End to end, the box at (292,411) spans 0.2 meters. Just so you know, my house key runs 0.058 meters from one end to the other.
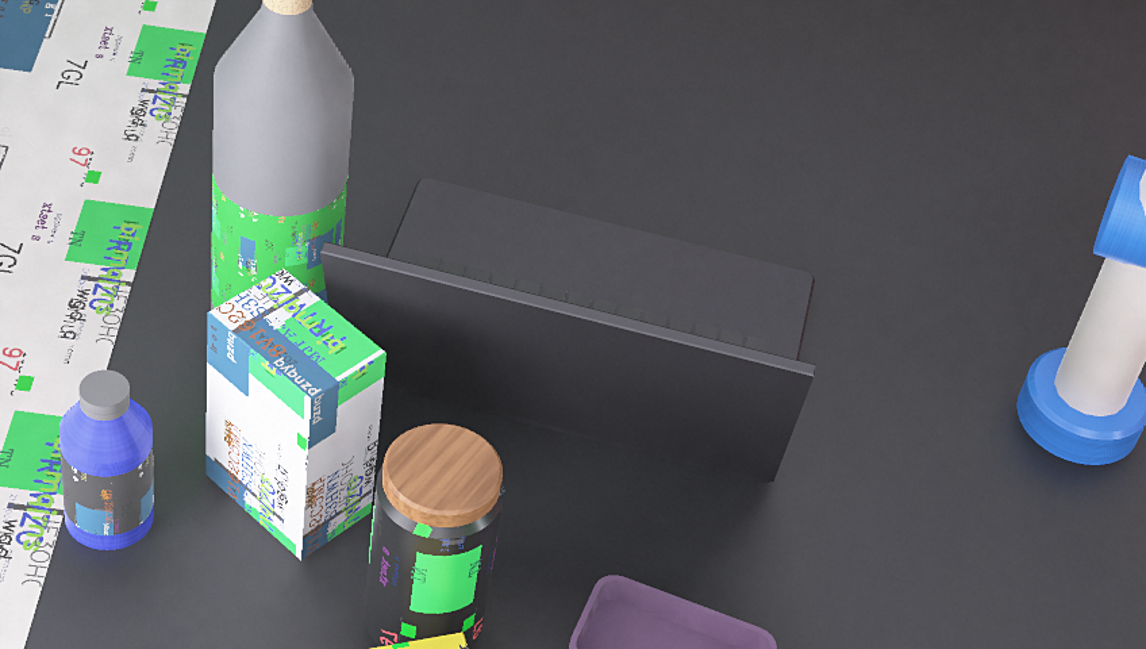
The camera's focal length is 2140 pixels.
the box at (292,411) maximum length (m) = 0.2
